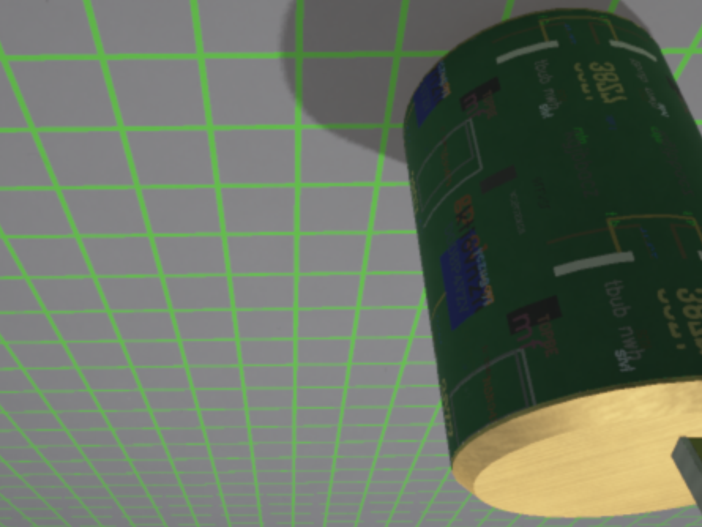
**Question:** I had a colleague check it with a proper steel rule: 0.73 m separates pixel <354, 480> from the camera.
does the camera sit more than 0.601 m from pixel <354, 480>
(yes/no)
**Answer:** Yes

